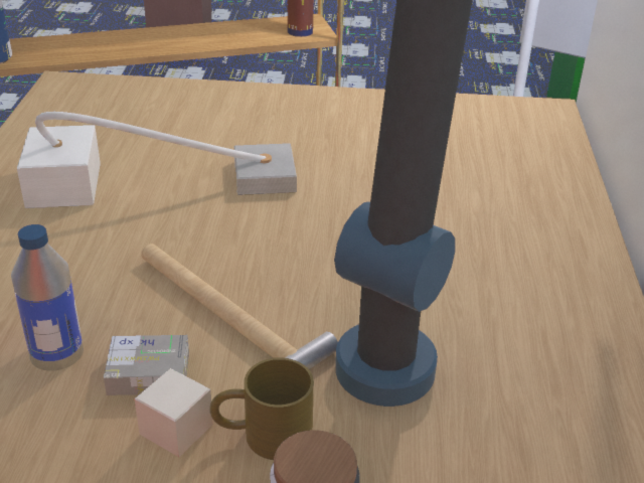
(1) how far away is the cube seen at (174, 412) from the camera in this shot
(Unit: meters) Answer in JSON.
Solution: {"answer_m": 0.905}
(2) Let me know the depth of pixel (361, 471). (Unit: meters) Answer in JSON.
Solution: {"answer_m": 0.919}
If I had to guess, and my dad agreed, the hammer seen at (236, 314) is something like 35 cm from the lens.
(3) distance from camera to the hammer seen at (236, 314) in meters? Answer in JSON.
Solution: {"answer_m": 1.081}
